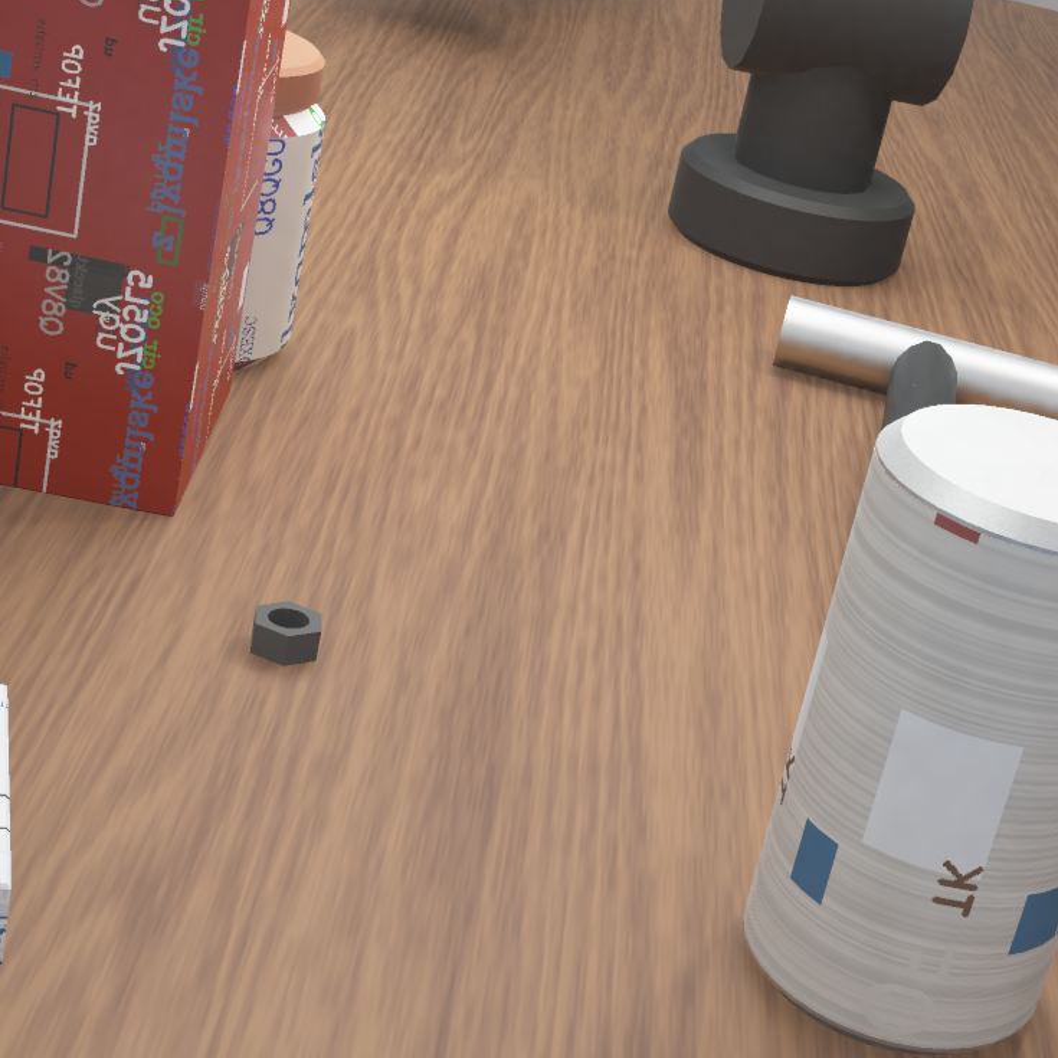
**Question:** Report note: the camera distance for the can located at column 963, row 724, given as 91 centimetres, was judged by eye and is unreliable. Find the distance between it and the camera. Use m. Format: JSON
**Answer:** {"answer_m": 0.423}

